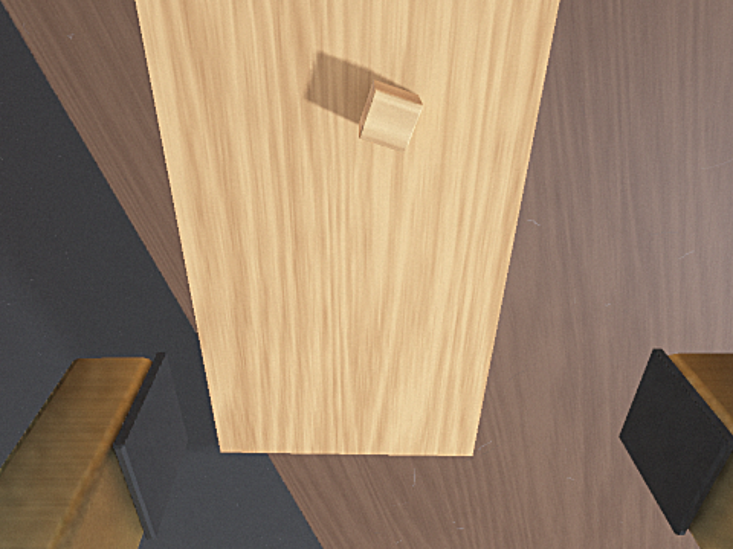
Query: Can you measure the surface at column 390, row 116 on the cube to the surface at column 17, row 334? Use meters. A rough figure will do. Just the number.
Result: 1.61
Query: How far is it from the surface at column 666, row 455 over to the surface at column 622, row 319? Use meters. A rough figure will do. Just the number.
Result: 0.32
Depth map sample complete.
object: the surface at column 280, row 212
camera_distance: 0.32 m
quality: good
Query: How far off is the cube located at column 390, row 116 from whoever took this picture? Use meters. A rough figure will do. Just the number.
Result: 0.26
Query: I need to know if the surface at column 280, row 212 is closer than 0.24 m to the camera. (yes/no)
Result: no
